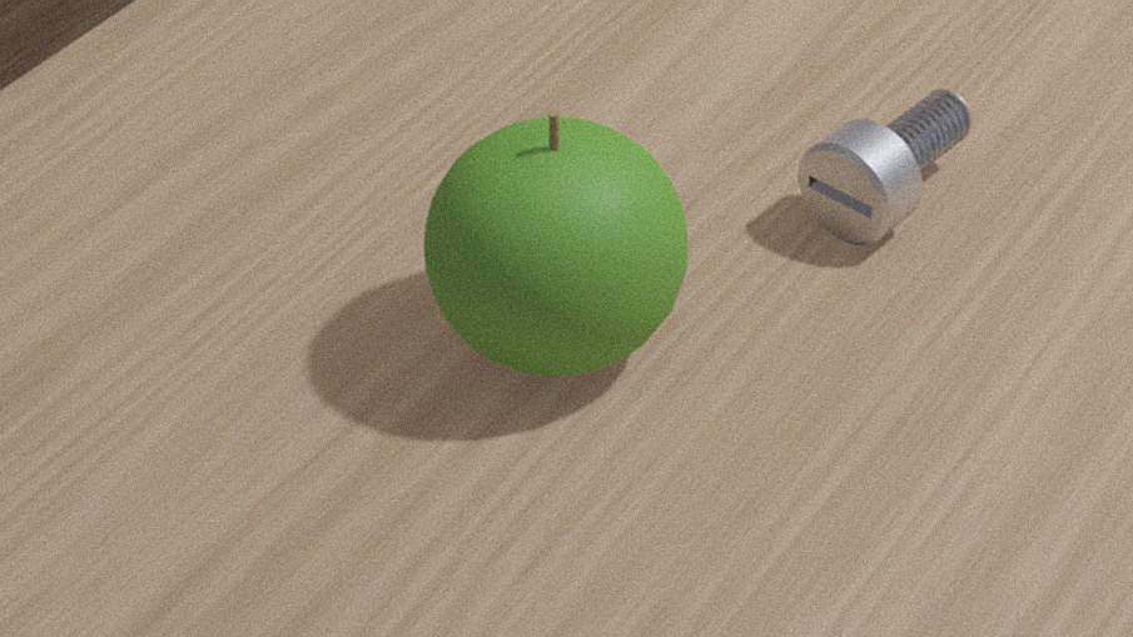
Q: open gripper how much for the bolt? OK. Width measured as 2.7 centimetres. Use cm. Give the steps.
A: True size = 2.7 cm (given)
So the width is 2.7 cm.
